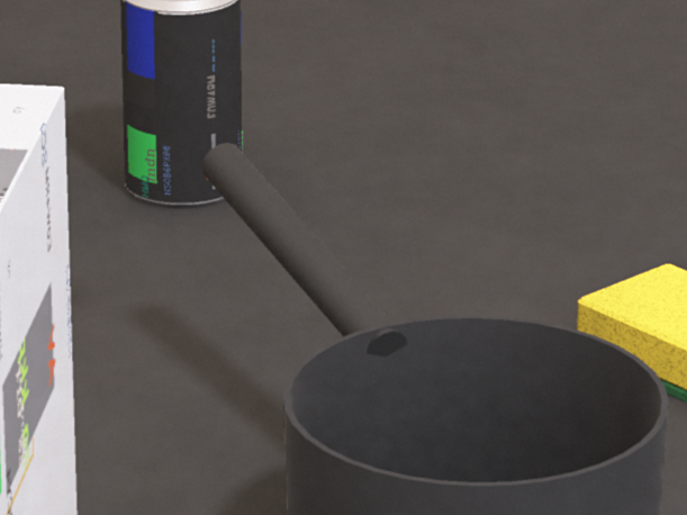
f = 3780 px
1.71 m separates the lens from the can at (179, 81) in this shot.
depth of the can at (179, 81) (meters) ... 1.71
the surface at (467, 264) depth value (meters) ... 1.68
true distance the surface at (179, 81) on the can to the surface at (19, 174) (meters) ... 0.55
